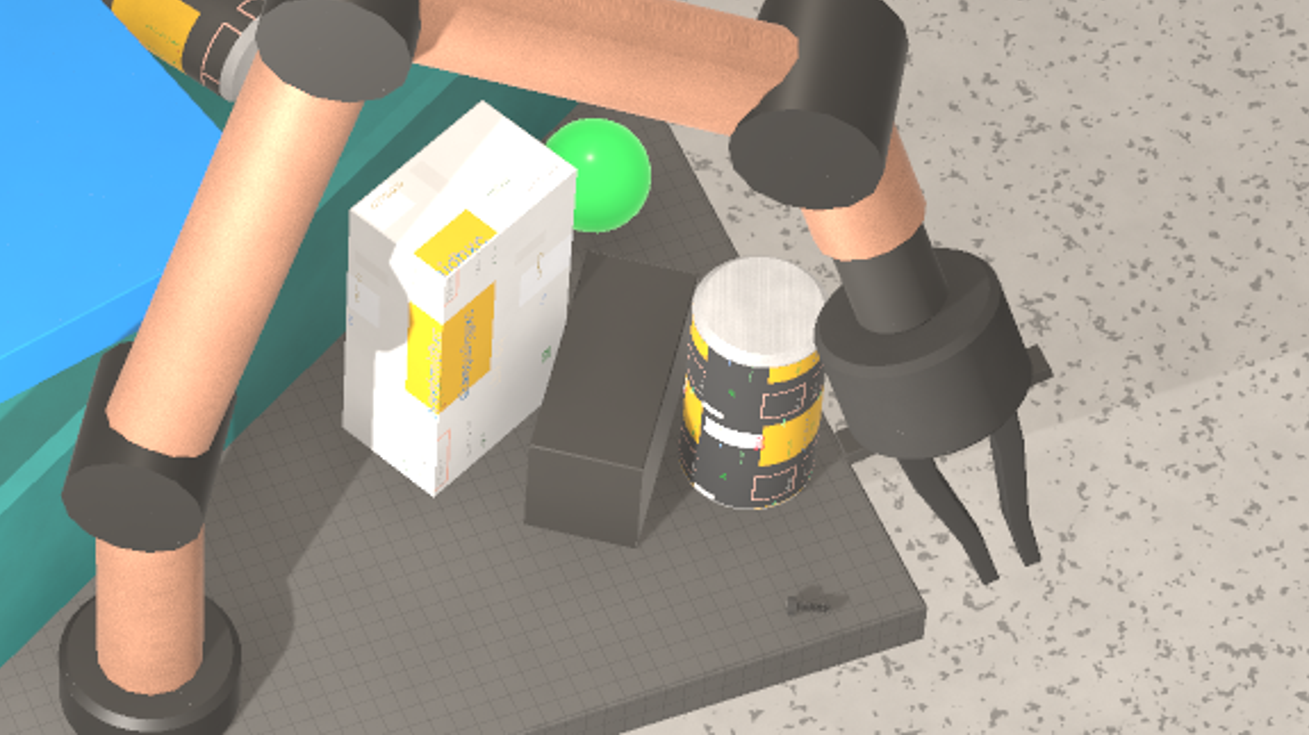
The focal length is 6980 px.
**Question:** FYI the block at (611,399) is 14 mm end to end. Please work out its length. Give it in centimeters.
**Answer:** Roughly 14 centimeters. The 14 mm figure must have the wrong number or unit.

